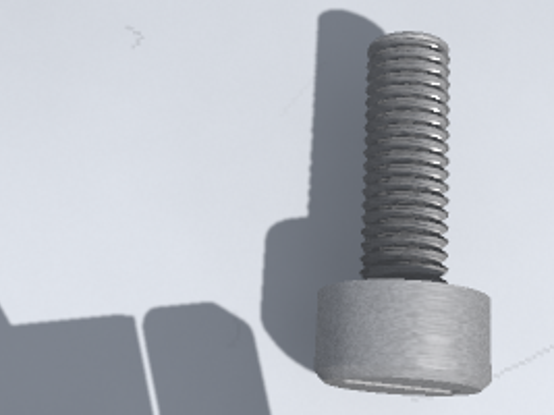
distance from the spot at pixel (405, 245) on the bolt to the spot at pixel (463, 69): 5.5 cm
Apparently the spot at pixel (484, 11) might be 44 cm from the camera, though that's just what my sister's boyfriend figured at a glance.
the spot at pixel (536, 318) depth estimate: 20.7 cm
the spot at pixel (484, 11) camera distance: 22.2 cm
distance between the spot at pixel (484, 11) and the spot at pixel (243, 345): 9.2 cm
